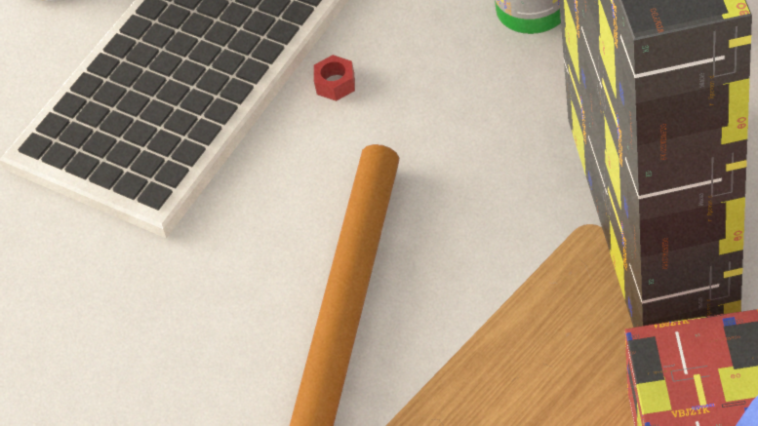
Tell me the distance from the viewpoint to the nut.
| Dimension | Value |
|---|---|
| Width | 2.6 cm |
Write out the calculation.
Actual span = 2.6 cm, as given
Opposite edges: (314, 79), (354, 76)
Span in pixels = √((354 − 314)² + (79 − 76)²) = 40 px
Focal length ≈ 1970 px
Distance from the camera = focal length × actual span / span in pixels = 1970 × 2.6 / 40 = 128.1 cm
